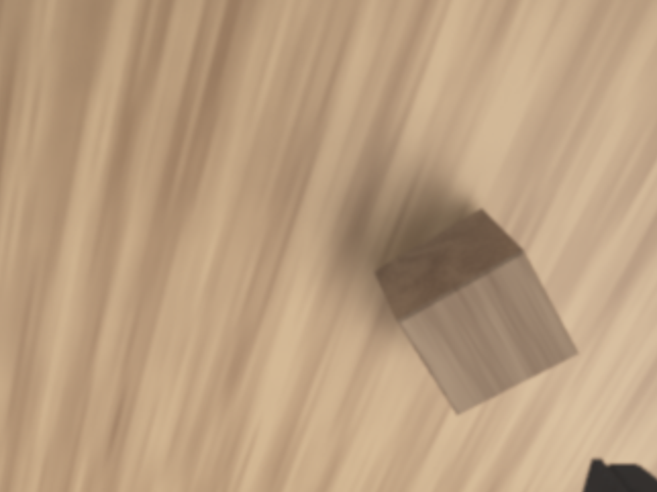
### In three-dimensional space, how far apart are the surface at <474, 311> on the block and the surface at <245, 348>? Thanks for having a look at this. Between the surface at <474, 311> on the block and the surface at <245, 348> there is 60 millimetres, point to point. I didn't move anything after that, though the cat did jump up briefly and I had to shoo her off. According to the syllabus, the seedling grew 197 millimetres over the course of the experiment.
60 millimetres.

